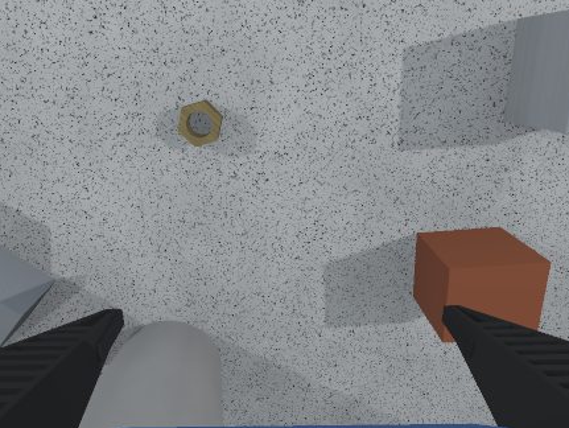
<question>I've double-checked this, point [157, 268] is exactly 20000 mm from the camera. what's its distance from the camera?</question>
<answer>20000 mm can't be right. It looks like about 230 mm.</answer>
